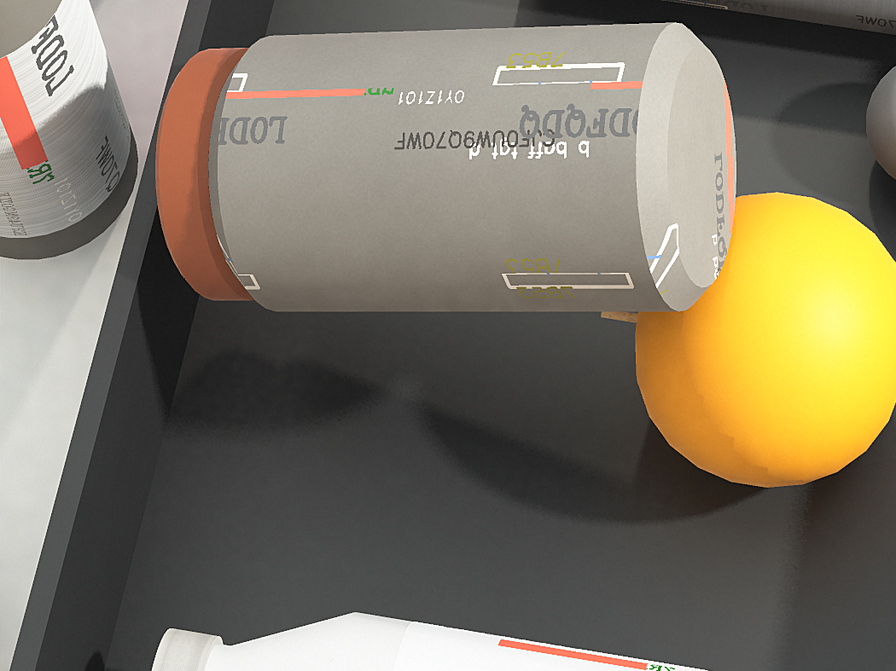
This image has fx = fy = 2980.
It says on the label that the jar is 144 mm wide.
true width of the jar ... 144 mm.
